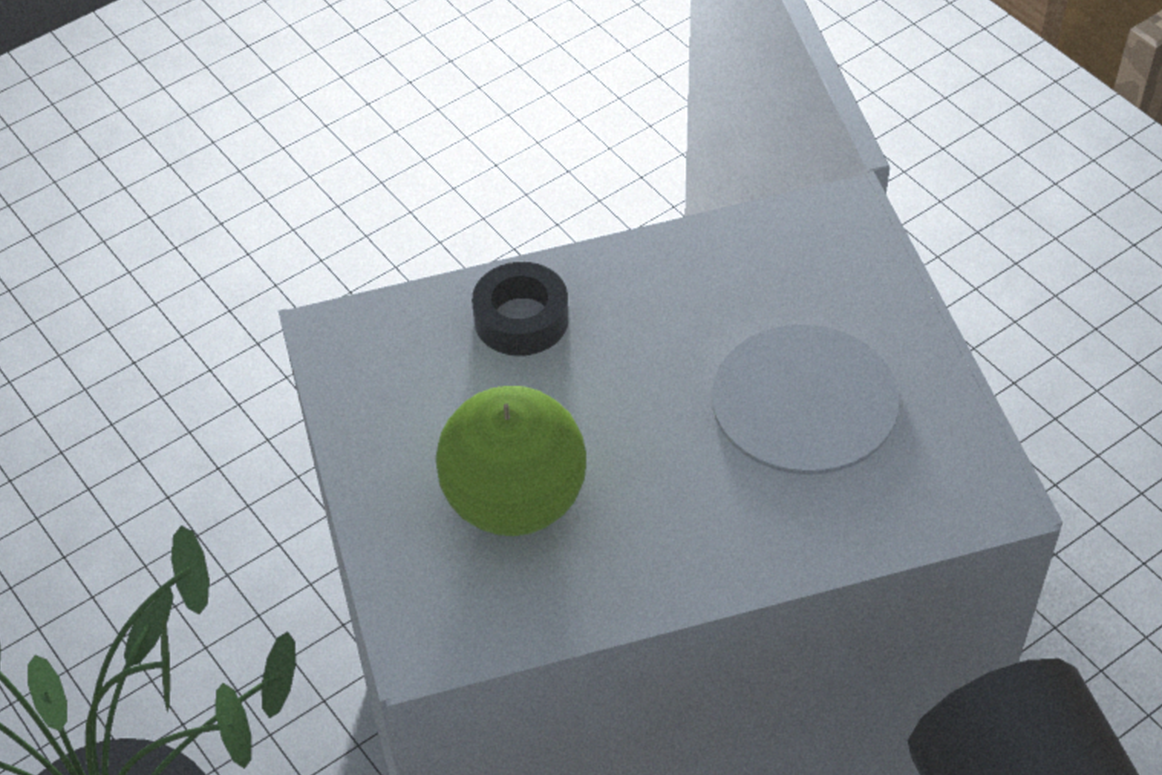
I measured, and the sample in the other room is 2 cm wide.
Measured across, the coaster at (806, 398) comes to 10 cm.
